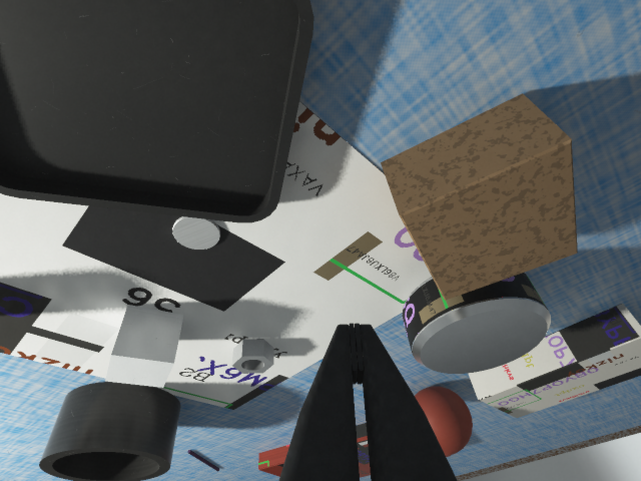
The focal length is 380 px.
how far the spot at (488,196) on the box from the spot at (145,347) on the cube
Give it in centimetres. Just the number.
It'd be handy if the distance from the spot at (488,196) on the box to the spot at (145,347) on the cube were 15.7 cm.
19.7

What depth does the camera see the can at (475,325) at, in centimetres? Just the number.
21.5

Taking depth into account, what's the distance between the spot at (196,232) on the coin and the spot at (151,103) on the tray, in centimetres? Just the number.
6.9

